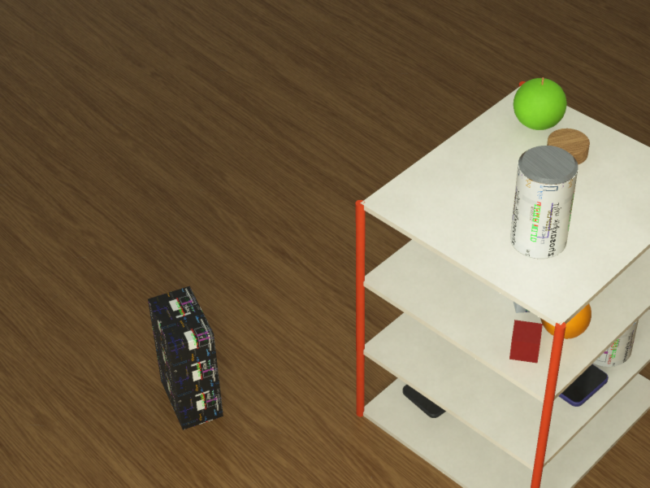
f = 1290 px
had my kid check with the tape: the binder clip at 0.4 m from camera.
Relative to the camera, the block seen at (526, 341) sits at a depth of 1.5 m.
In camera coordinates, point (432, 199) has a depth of 1.6 m.
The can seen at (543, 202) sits 1.4 m from the camera.
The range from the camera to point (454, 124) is 2.3 m.
